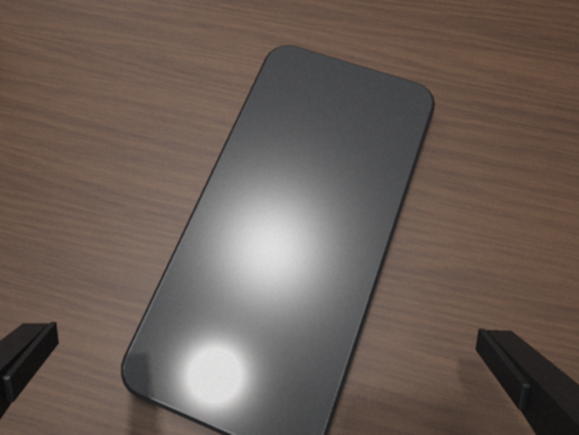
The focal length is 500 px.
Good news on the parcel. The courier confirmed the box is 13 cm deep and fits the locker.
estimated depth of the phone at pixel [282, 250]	18 cm.
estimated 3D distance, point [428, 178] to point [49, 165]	16 cm.
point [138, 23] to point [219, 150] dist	8 cm.
